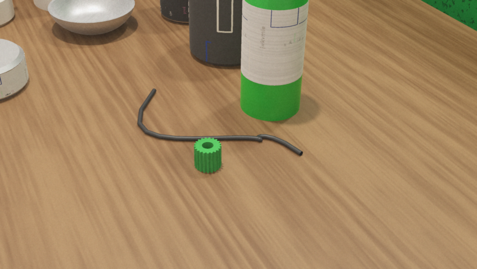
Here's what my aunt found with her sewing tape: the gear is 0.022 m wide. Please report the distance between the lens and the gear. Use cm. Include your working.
Real span = 2.2 cm (from the question)
Edge pixels: (194, 155), (221, 155)
Span in pixels = 221 - 194 = 27 px
Focal length ≈ 640 px
Distance from the camera = focal length · real span / span in pixels = 640 · 2.2 / 27 = 52.1 cm
